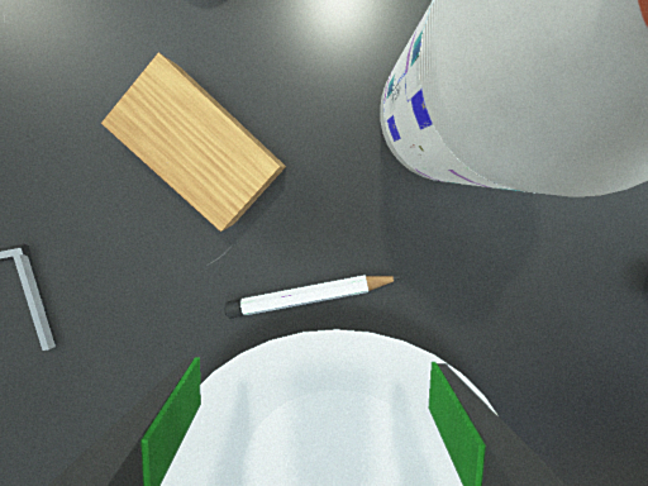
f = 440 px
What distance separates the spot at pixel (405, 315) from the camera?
8.4 inches
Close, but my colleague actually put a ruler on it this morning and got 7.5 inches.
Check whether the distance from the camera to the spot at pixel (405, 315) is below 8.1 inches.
Yes
